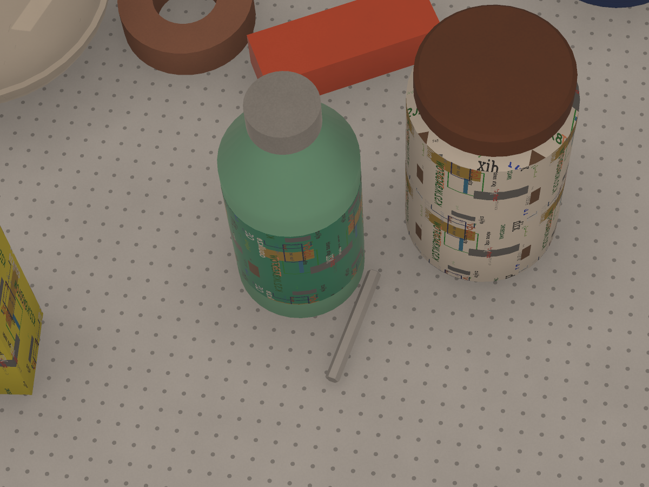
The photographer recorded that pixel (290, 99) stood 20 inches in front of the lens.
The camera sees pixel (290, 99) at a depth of 20 inches.
